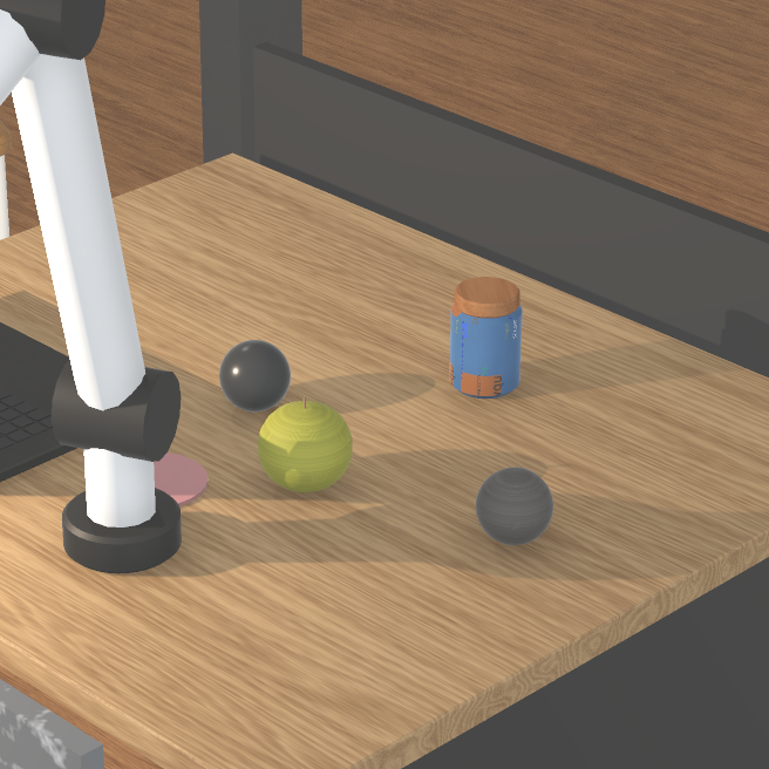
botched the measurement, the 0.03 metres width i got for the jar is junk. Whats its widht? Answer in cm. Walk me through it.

Depth ≈ 267.9 cm
Endpoints: (450, 336), (520, 338)
Apparent size = √((520 - 450)² + (338 - 336)²) = 70 px
Focal length ≈ 2880 px
True size = depth · apparent size / focal length = 267.9 · 70 / 2880 = 6.5 cm
